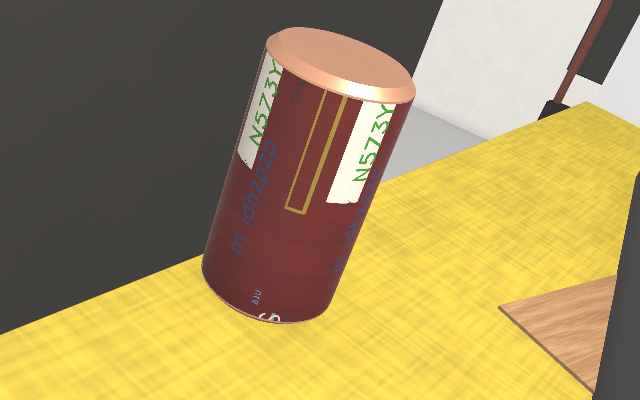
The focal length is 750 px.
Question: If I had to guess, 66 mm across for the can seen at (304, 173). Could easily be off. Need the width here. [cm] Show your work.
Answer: Depth ≈ 32.5 cm
Opposite edges: (234, 151), (370, 205)
Apparent size = √((370 - 234)² + (205 - 151)²) = 146 px
Physical size = depth · apparent size / focal length = 32.5 · 146 / 750 = 6.3 cm
